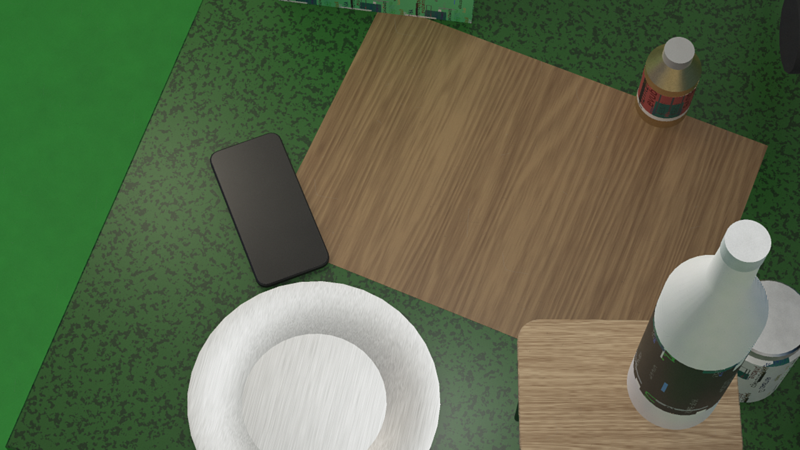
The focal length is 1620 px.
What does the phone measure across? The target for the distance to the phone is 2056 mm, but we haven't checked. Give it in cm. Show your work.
Distance ~ 163.9 cm
Edge pixels: (234, 223), (304, 195)
Size in pixels = sqrt((304 - 234)**2 + (223 - 195)**2) = 75 px
Real size = distance * size in pixels / focal length = 163.9 * 75 / 1620 = 7.6 cm
